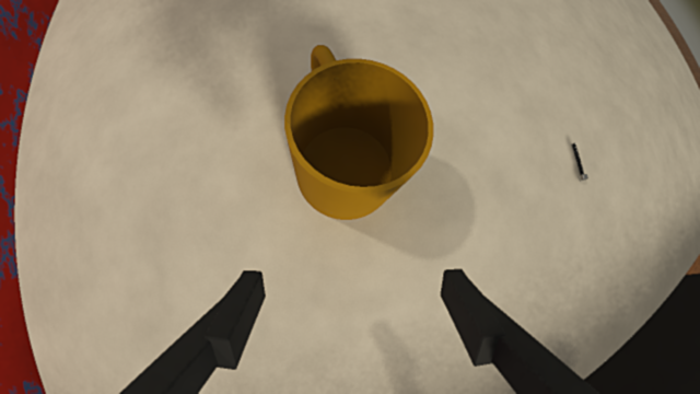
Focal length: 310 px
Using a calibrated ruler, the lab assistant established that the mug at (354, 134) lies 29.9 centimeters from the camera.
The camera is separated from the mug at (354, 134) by 29.9 centimeters.
